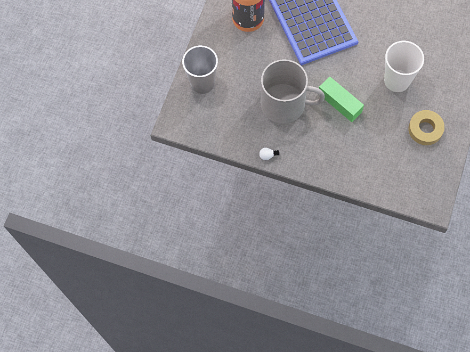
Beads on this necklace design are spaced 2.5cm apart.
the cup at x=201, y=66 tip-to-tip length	10cm
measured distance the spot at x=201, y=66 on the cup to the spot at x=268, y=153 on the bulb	23cm
